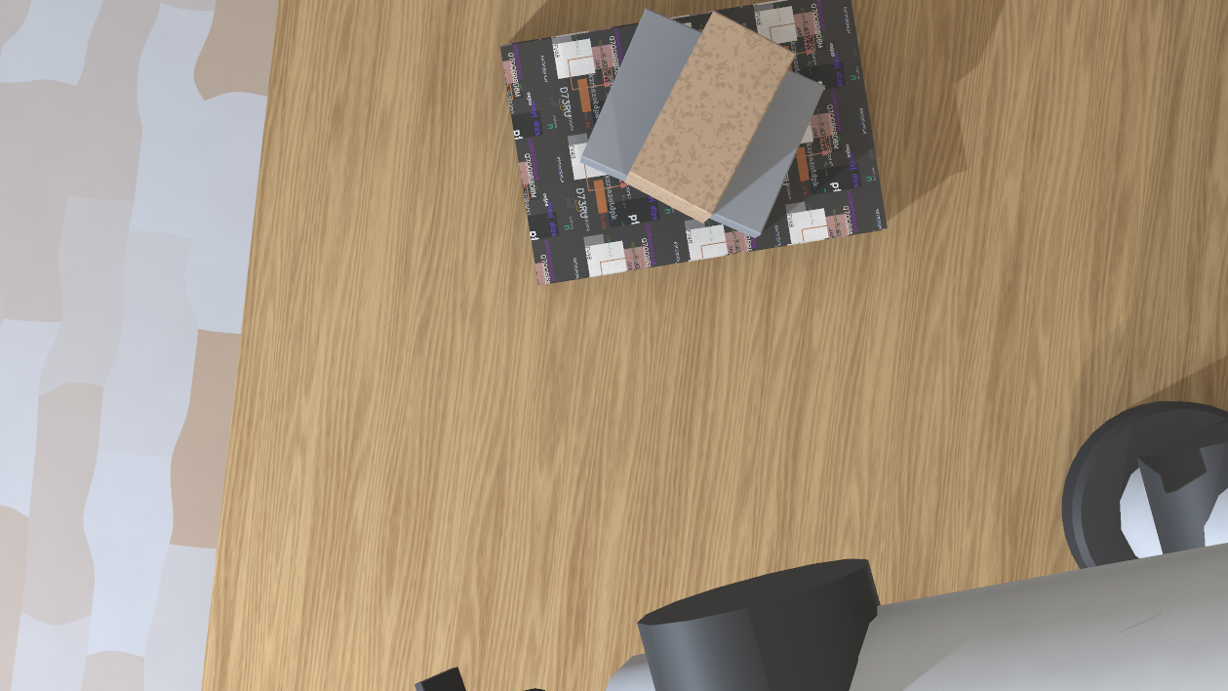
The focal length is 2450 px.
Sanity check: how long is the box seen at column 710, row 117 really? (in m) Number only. 0.1
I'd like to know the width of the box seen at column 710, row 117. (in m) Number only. 0.05
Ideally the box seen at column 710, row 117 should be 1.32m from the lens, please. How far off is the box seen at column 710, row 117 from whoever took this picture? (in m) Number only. 1.23
